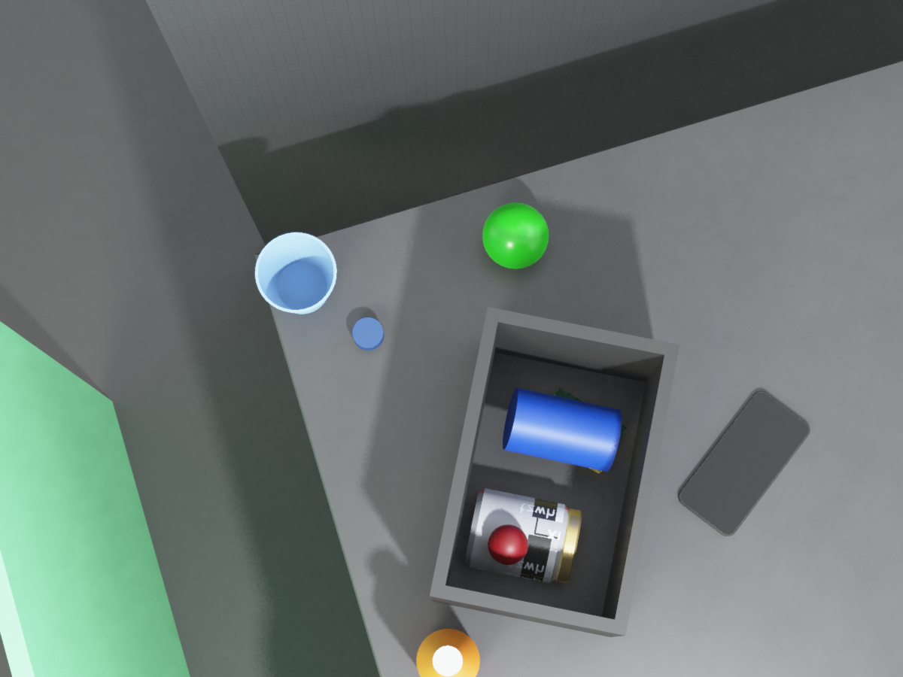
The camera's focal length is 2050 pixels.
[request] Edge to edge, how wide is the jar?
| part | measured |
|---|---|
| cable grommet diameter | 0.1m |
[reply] Approx. 0.11m
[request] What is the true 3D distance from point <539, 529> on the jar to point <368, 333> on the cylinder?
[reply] Approx. 0.3m
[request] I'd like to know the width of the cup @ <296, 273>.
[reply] Approx. 0.09m
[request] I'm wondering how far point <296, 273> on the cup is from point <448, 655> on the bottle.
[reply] Approx. 0.51m
